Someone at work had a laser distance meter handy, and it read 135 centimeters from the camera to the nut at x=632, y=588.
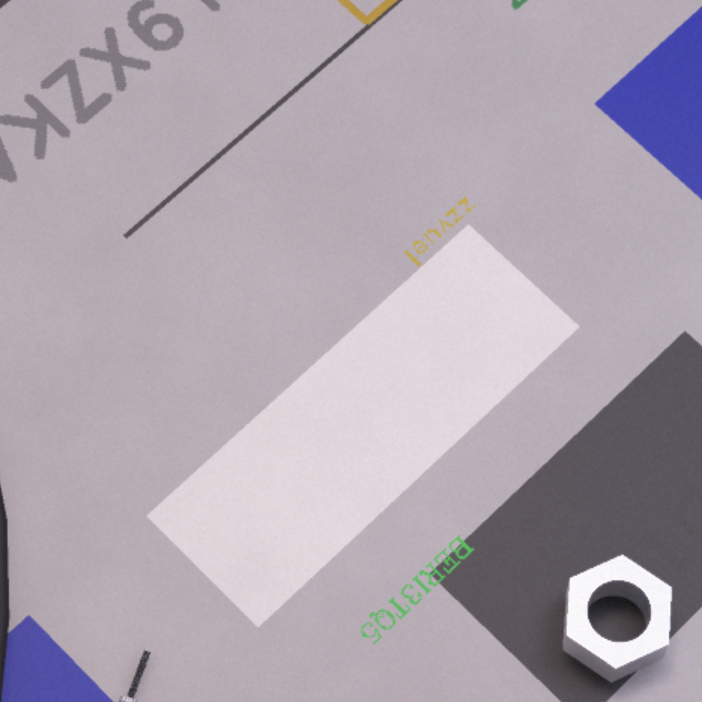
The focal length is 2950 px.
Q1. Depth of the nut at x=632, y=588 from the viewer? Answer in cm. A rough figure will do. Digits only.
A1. 135

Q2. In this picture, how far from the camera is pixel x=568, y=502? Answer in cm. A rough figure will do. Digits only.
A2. 138

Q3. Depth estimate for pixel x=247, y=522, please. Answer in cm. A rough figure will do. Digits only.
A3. 138

